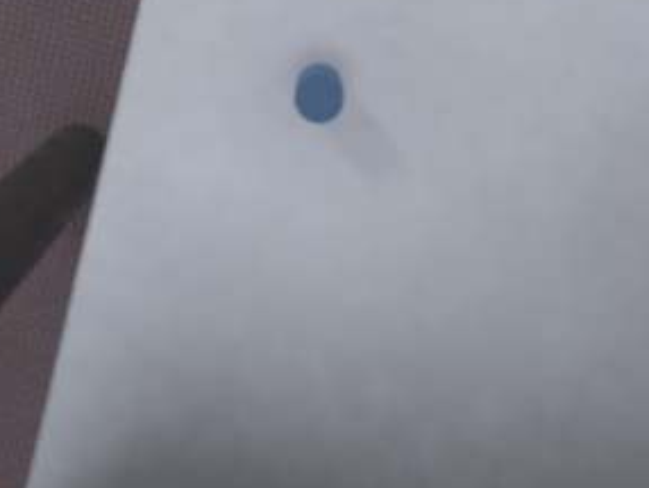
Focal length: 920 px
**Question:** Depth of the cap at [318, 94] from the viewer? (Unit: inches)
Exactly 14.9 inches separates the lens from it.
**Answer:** 14.9

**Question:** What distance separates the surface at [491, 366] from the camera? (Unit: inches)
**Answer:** 17.8

